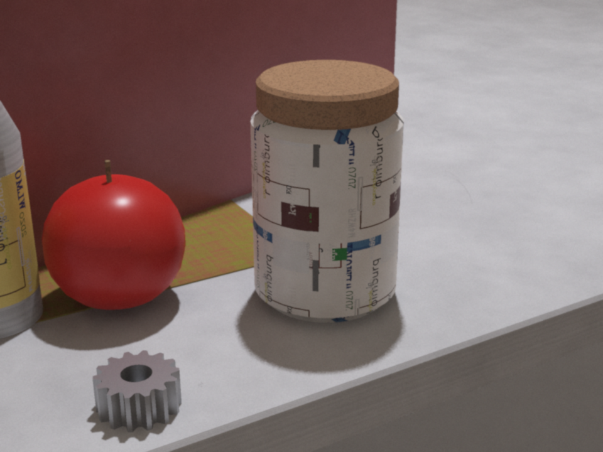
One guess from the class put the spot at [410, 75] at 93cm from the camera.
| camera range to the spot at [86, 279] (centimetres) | 41 |
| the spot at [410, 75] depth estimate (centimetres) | 83 |
